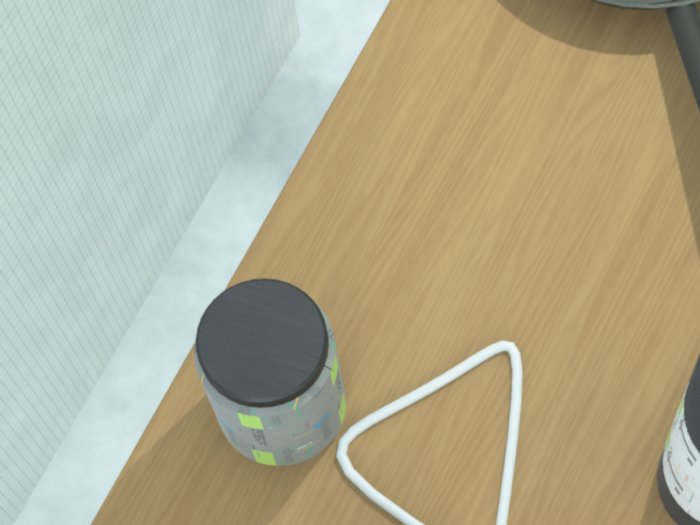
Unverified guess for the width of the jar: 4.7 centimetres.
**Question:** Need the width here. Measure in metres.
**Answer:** Something like 0.083 m.

